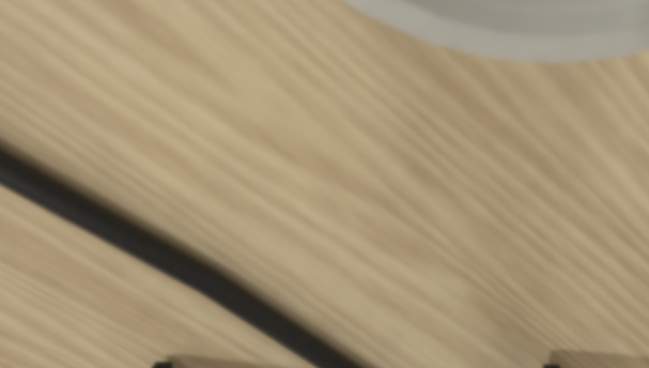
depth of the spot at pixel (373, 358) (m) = 0.131
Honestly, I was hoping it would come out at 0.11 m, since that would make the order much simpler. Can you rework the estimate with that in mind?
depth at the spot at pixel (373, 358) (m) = 0.131
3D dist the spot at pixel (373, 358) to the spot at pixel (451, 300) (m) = 0.022
